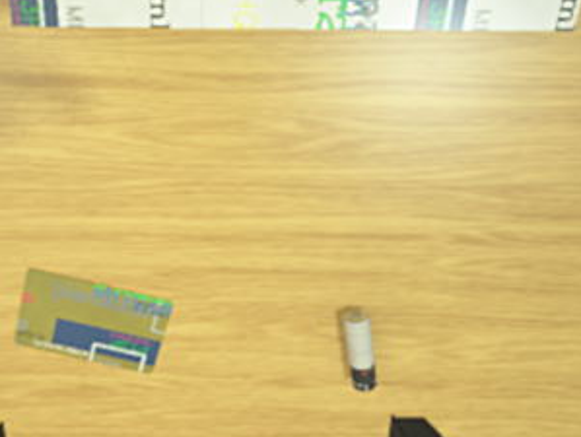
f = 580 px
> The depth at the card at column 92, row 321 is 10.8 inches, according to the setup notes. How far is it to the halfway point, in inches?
5.4
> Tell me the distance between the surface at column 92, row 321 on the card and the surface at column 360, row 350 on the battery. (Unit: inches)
5.1
